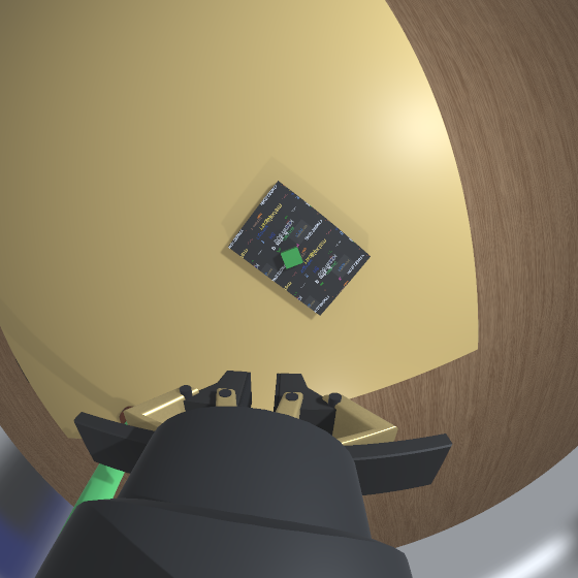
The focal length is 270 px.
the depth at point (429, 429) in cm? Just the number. 161.7
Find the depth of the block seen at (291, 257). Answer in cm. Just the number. 37.7
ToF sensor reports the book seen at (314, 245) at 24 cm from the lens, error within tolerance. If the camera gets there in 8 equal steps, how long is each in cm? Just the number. 3
